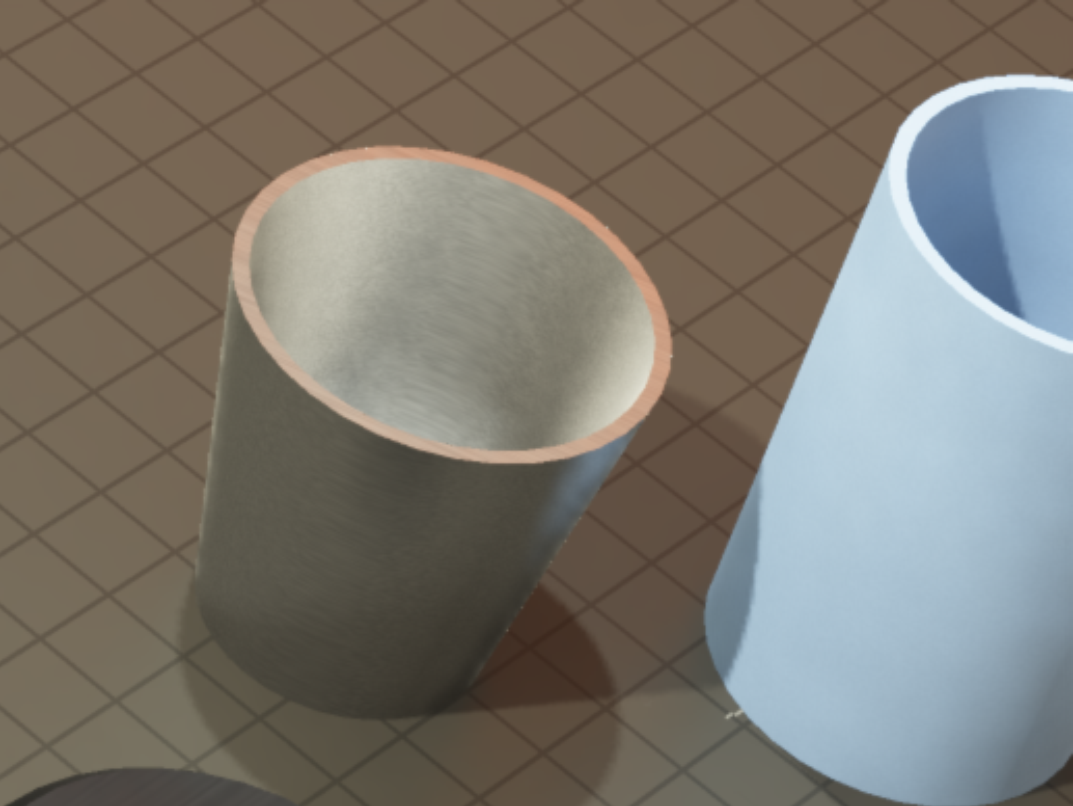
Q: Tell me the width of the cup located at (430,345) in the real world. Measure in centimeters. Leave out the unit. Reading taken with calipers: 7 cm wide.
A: 7
